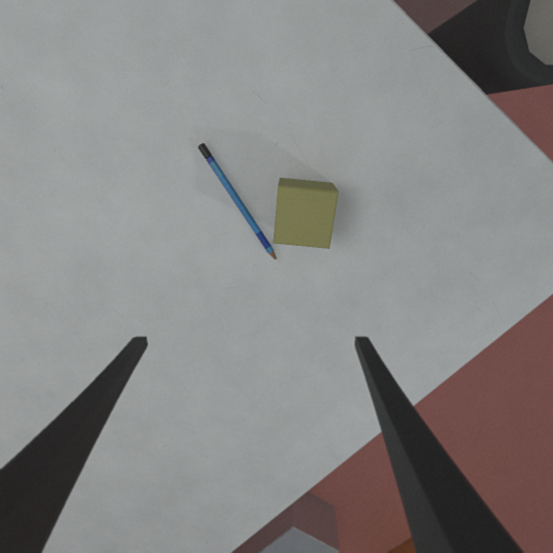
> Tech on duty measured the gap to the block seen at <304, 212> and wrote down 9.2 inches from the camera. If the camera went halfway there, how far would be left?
4.6 inches
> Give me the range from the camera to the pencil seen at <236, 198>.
~10.5 inches
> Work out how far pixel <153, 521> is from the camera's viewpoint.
~17.3 inches
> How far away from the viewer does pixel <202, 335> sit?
~12.8 inches
